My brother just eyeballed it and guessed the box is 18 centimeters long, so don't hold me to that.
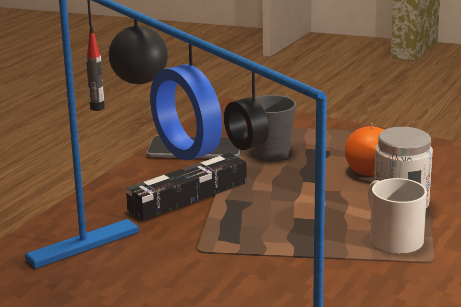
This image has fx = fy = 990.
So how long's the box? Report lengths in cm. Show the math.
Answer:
Depth ≈ 150.9 cm
Edges: (127, 206), (246, 166)
Apparent span = √((246 - 127)² + (206 - 166)²) = 126 px
Real span = depth · apparent span / focal length = 150.9 · 126 / 990 = 19.2 cm
